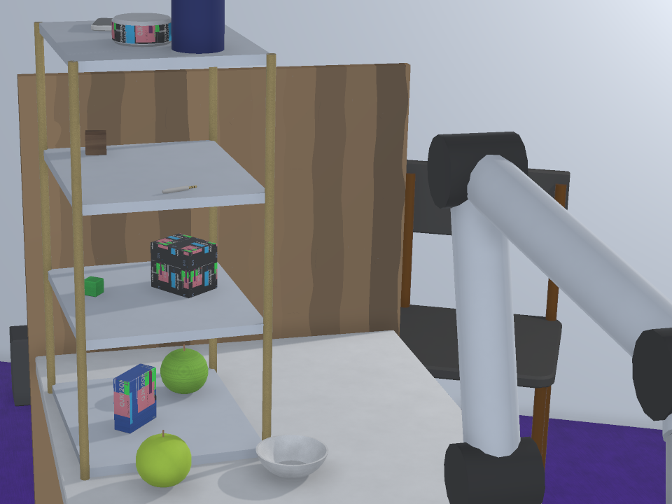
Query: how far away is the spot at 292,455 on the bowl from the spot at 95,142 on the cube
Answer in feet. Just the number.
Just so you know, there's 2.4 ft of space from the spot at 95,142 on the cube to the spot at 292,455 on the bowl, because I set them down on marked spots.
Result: 2.4
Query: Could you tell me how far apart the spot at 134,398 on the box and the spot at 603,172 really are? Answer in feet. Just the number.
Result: 9.6
